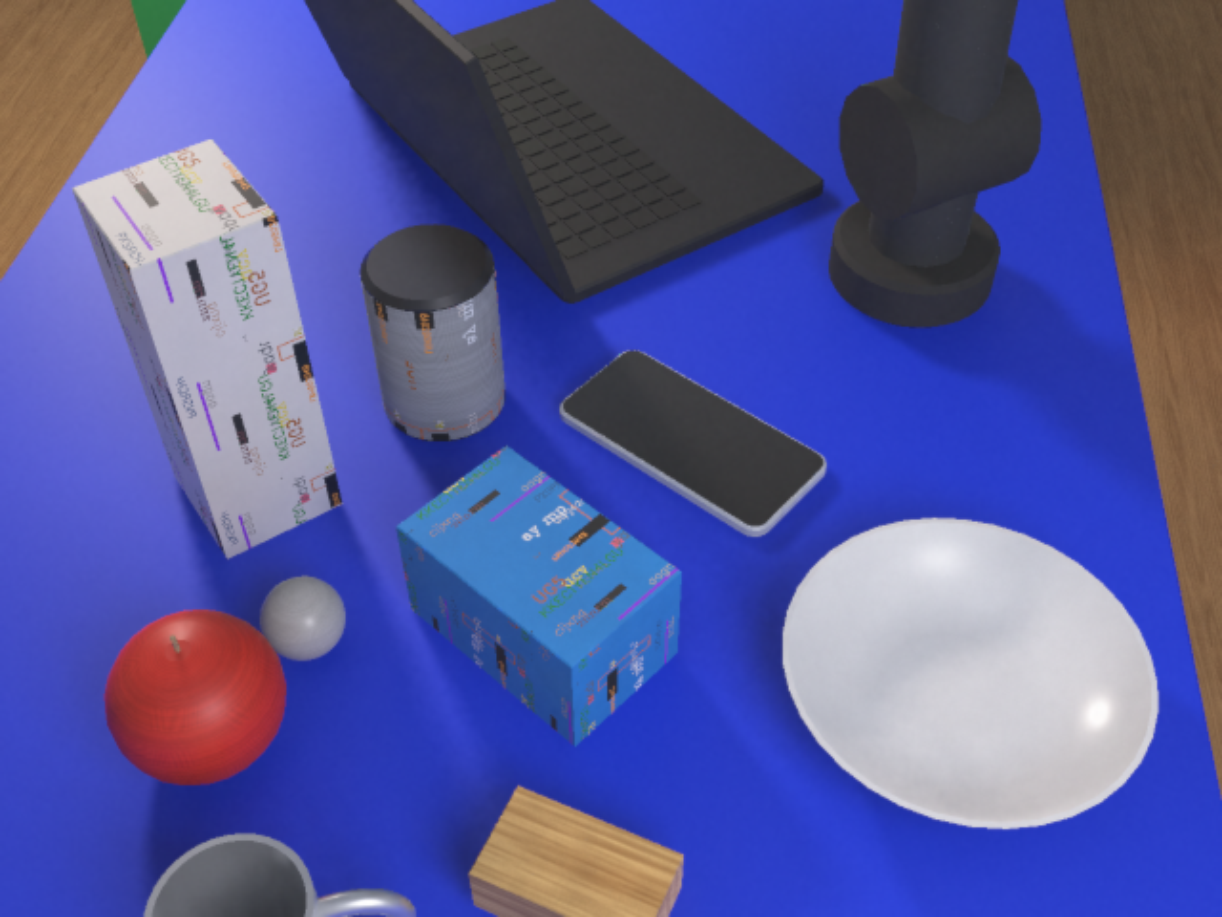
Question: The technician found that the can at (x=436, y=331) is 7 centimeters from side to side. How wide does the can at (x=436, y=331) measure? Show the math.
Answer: Physical size ≈ 7.0 cm (your figure)
Answer: 7.0 cm
